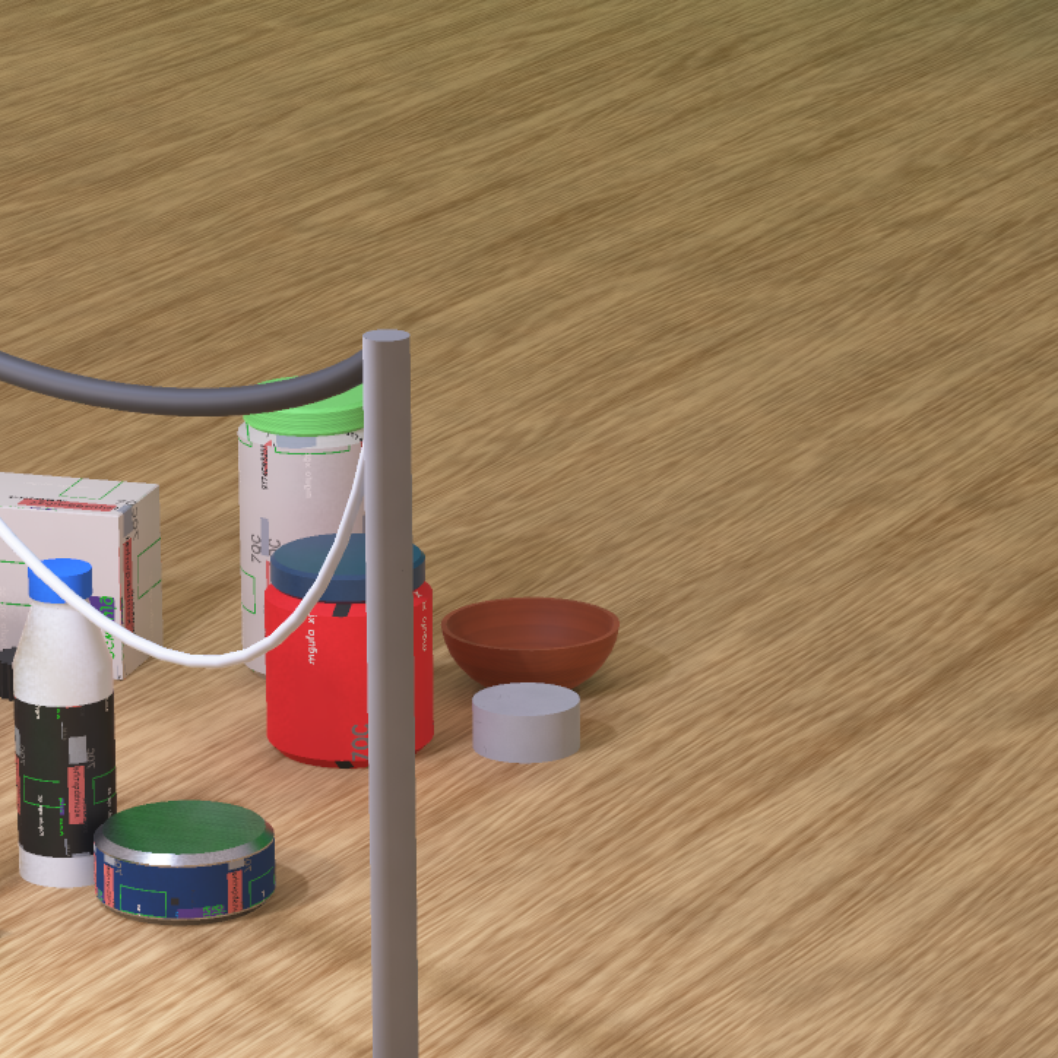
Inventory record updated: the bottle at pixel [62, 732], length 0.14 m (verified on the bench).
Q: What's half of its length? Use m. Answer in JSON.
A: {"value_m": 0.07}
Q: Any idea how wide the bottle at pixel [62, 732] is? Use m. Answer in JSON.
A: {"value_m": 0.05}
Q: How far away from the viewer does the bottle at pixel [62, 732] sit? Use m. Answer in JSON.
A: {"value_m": 2.8}
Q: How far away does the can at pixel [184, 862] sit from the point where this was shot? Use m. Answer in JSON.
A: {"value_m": 2.76}
